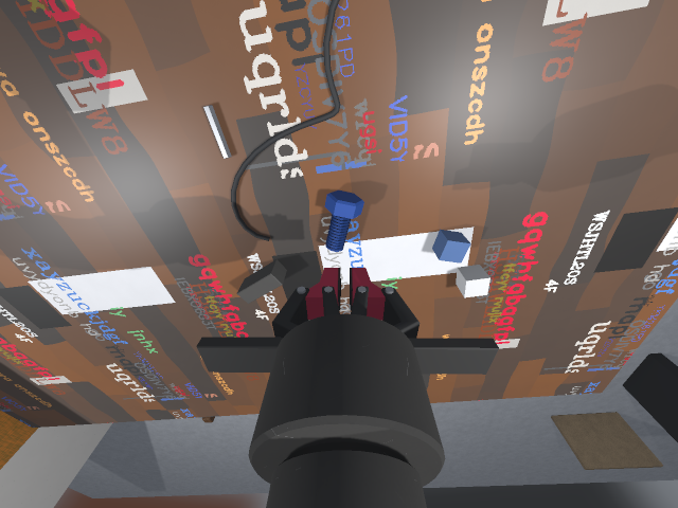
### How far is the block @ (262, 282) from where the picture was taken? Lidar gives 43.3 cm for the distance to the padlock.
27 cm

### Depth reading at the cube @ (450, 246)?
24.8 cm

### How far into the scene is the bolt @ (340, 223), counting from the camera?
23.5 cm

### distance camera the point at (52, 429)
152.2 cm

